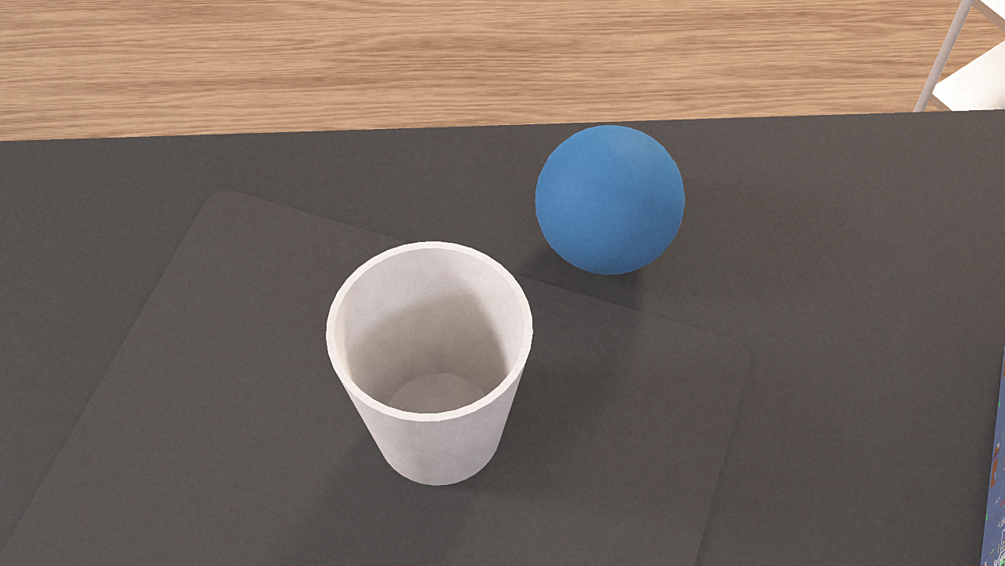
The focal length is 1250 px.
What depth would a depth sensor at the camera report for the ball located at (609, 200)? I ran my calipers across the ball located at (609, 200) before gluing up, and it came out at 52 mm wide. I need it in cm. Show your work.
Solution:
Actual size ≈ 5.2 cm, as given
Endpoints: (549, 245), (669, 155)
Size in pixels = √((669 − 549)² + (245 − 155)²) = 150 px
Depth = focal length × actual size ÷ size in pixels = 1250 × 5.2 ÷ 150 = 43.3 cm
